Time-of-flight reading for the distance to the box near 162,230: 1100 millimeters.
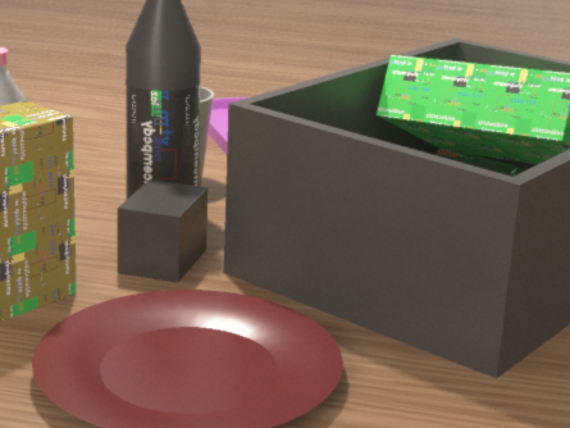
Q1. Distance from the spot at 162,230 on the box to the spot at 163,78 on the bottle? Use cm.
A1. Approximately 16.6 cm

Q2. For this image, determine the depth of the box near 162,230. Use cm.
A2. 110 cm

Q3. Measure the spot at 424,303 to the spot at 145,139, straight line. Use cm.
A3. Approximately 36.1 cm

